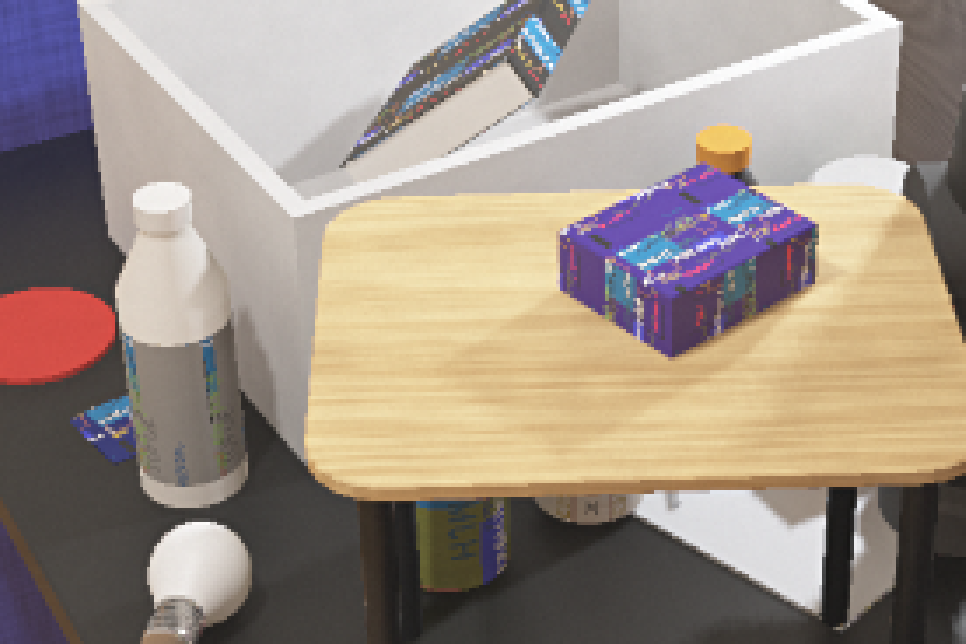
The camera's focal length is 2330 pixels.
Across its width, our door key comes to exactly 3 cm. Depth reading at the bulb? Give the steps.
Physical size ≈ 4.4 cm
Endpoints: (154, 558), (216, 620)
Size in the image = √((216 − 154)² + (620 − 558)²) = 88 px
Depth = focal length × physical size ÷ size in the image = 2330 × 4.4 ÷ 88 = 116.5 cm
